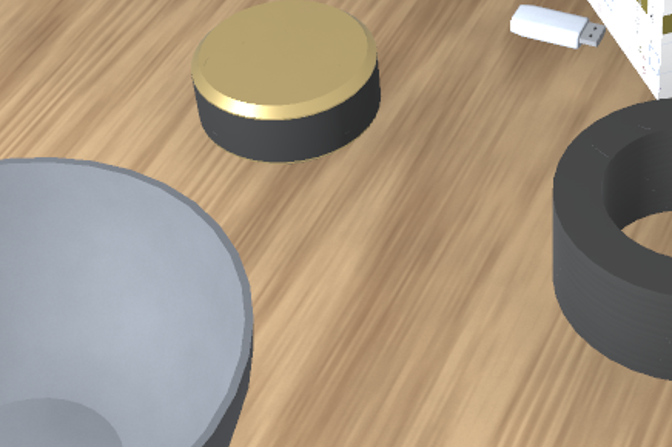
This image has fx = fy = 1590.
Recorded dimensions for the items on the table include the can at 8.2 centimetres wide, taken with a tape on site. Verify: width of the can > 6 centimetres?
Yes.
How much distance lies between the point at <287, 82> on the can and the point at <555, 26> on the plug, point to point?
About 14.3 centimetres.
